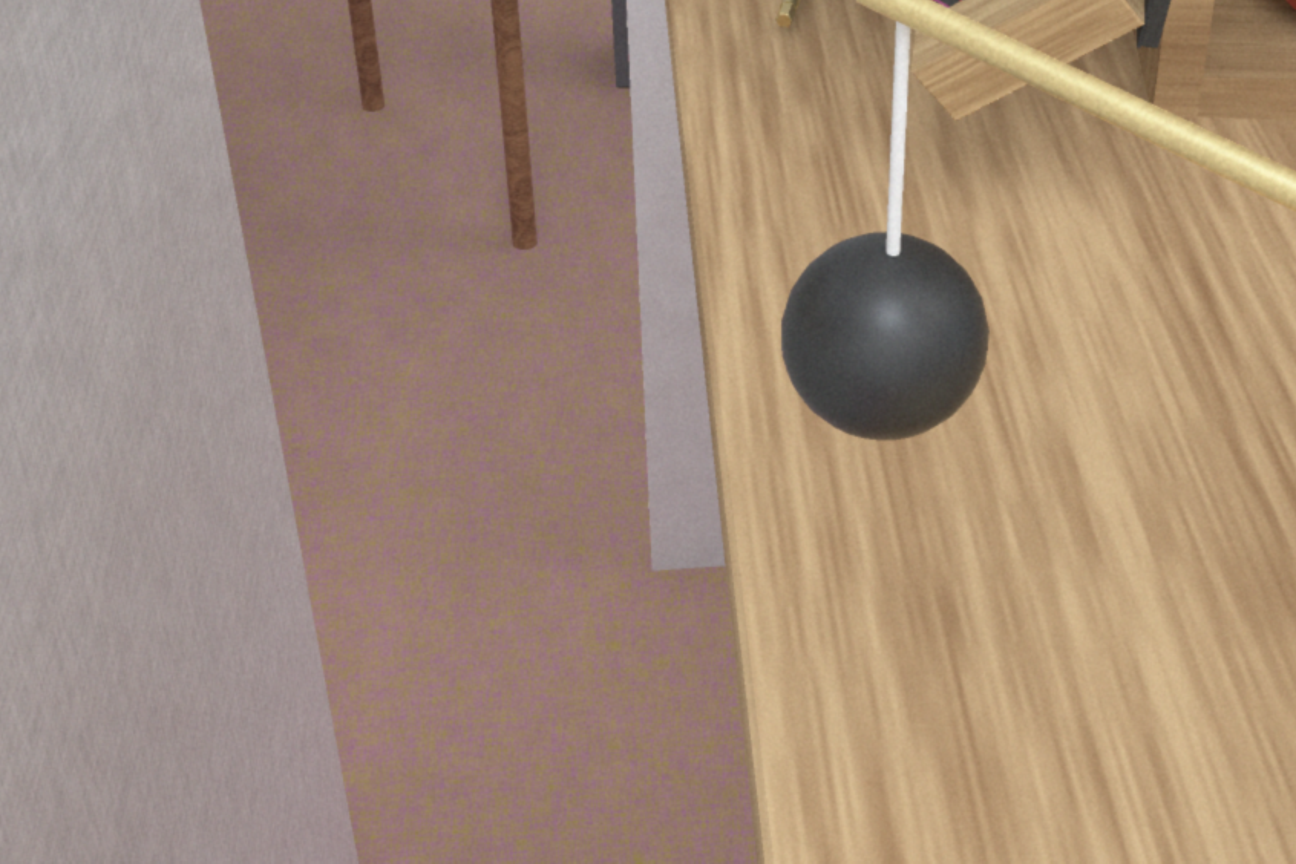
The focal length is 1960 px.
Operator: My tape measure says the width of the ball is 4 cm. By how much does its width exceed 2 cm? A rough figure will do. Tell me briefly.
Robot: That comes to 2 cm.
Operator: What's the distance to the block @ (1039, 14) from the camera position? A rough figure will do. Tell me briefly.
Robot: Depth: 64 cm.
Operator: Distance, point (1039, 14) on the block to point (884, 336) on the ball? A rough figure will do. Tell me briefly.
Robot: 29 cm
